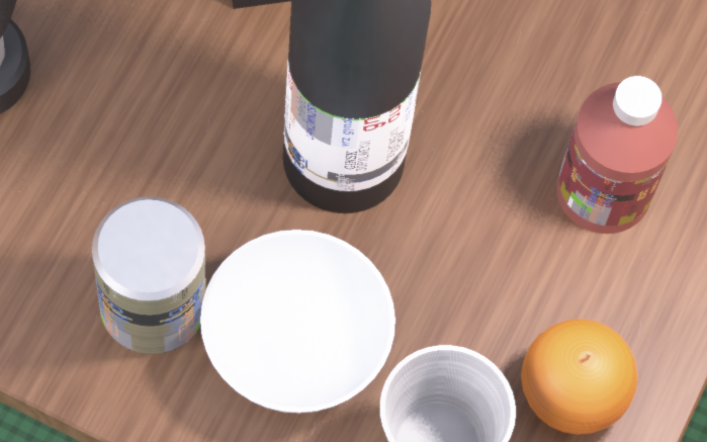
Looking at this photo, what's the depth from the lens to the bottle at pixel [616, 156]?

1.55 m

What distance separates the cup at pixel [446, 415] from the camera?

1.59 m

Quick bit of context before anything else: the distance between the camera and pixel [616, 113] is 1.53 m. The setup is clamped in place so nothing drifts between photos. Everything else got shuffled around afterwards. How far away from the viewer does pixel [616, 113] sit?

1.53 m

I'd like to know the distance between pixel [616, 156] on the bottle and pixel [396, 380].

0.21 m

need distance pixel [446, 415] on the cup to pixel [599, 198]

0.18 m

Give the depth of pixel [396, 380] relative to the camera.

1.52 m

